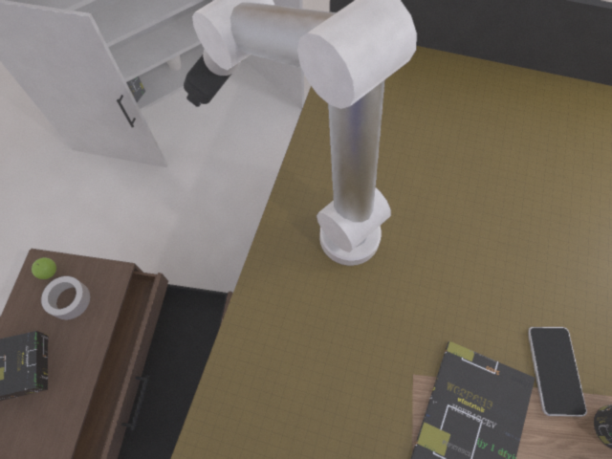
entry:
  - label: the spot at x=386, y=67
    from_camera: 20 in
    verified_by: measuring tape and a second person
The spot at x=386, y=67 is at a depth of 20 in.
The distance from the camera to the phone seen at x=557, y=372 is 32 in.
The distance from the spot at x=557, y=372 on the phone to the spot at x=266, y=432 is 20 in.
